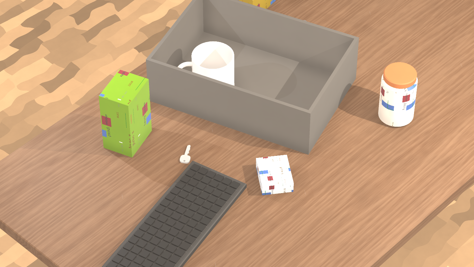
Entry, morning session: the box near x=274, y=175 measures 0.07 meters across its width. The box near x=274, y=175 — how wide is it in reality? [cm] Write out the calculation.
Actual size ≈ 7.0 cm (your figure)
So the width is 7.0 cm.
